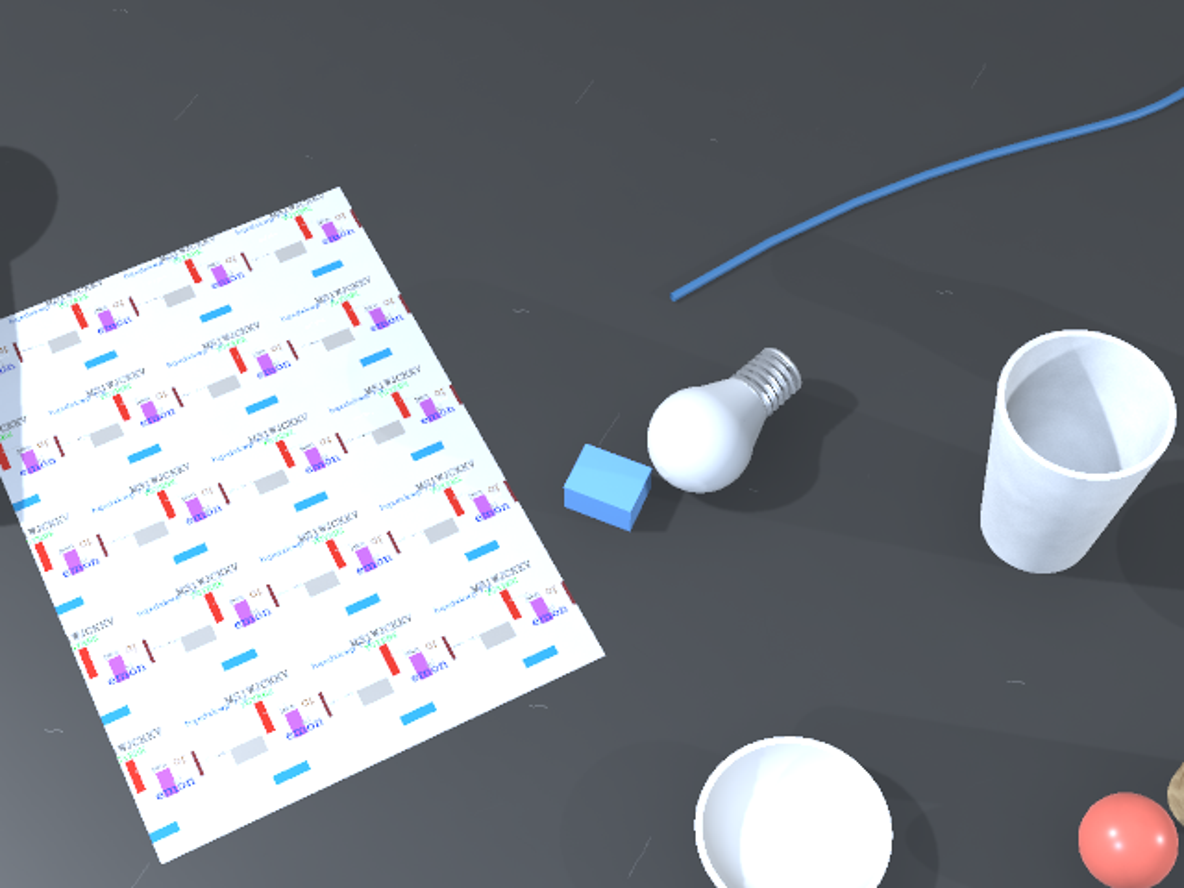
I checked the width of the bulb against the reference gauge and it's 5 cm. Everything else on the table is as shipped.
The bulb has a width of 5 cm.
